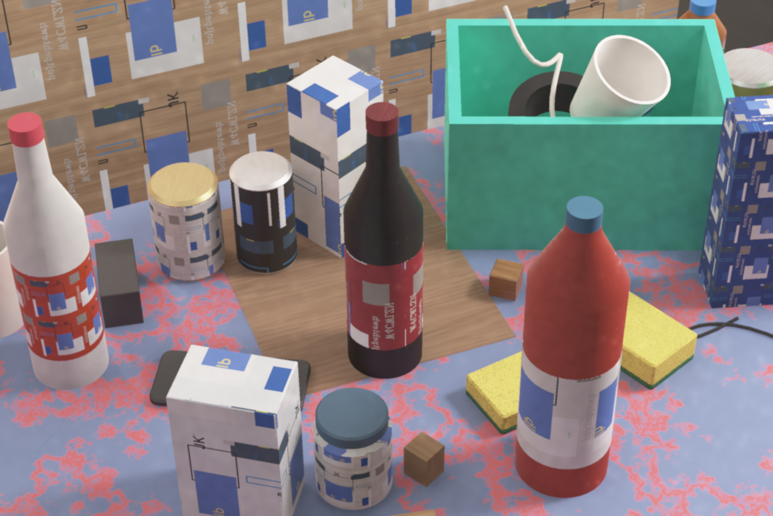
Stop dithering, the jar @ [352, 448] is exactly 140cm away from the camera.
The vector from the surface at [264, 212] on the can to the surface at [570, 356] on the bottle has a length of 43cm.
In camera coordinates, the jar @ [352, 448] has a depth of 140cm.
